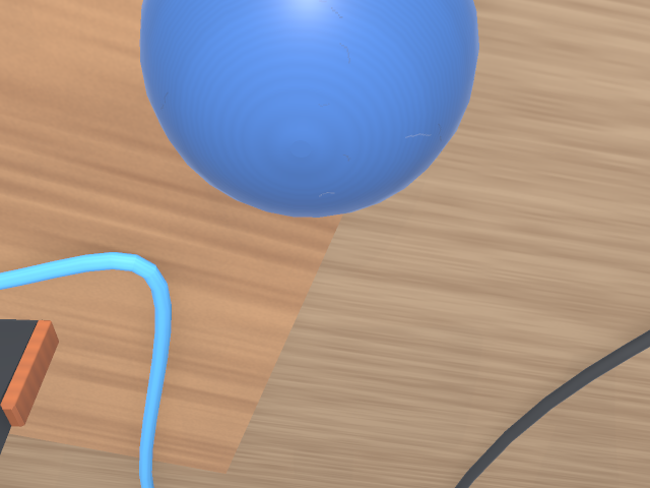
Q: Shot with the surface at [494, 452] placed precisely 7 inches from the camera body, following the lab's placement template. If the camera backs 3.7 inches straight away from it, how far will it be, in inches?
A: It works out to 10.7 inches.
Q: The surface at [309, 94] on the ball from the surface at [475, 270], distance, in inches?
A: Straight line: 3.2 inches.
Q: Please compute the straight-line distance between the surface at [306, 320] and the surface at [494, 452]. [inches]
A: I get 2.6 inches.
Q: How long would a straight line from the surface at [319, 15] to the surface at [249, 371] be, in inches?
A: 4.4 inches
